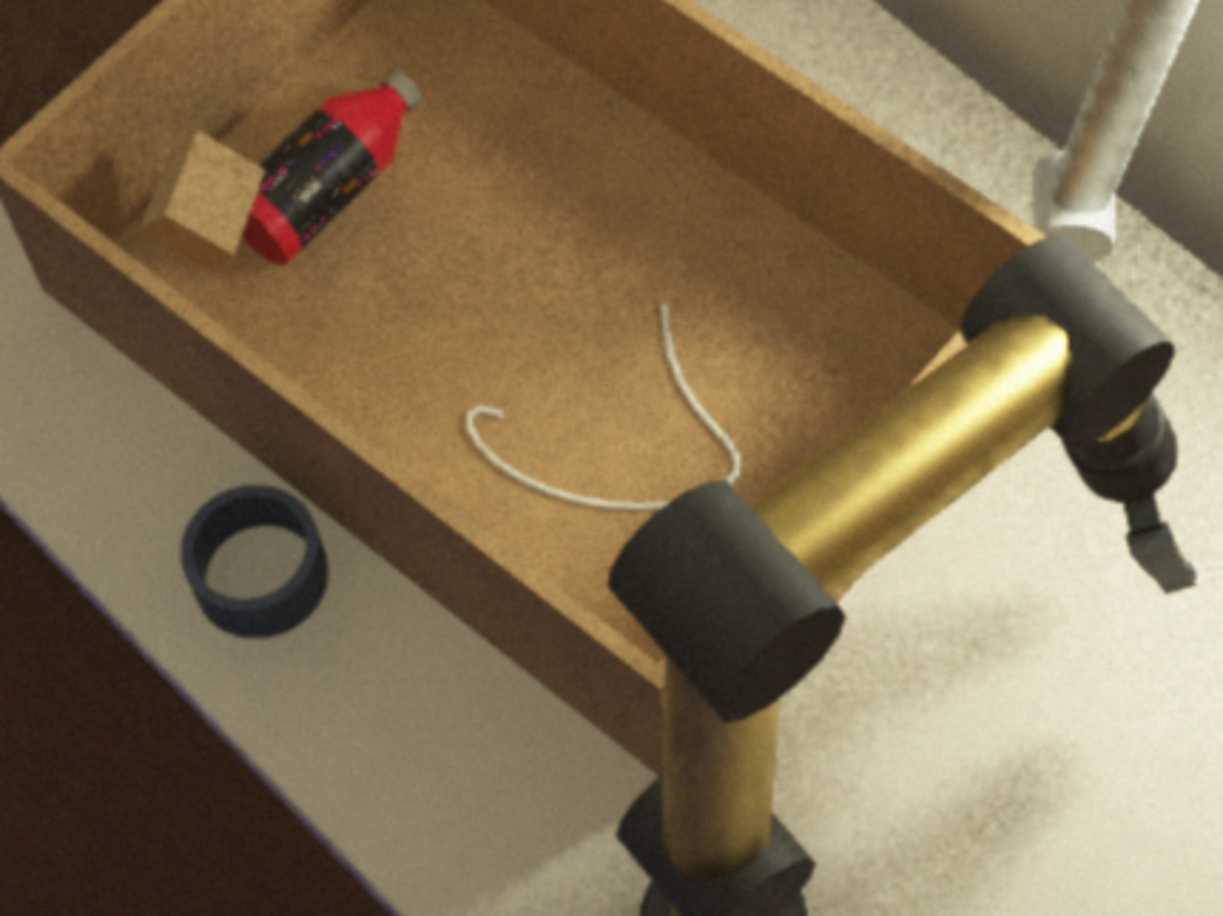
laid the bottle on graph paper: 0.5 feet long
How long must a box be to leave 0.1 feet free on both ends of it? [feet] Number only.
0.7

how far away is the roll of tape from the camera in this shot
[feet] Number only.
6

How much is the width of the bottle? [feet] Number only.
0.2

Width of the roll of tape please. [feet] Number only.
0.3

